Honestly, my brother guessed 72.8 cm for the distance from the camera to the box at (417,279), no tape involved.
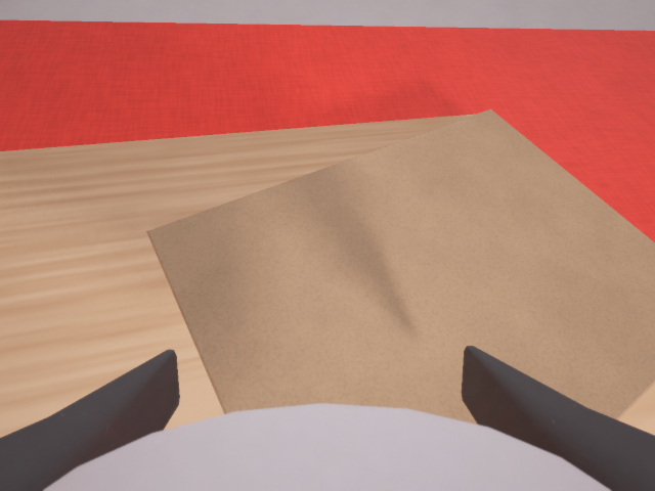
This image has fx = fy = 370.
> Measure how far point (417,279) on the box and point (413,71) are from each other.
20.5 cm.
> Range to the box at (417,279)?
13.8 cm.
